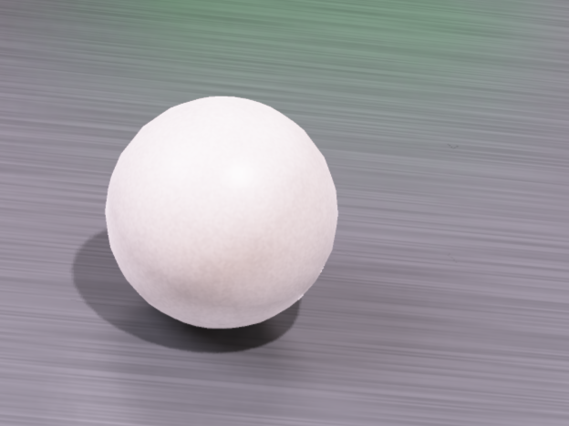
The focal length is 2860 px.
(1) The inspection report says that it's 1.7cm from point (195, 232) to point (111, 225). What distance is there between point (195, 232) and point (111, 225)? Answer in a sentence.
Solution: The answer is 1.7cm.
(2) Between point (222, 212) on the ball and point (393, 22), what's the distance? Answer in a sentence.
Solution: It comes to 13.3cm.
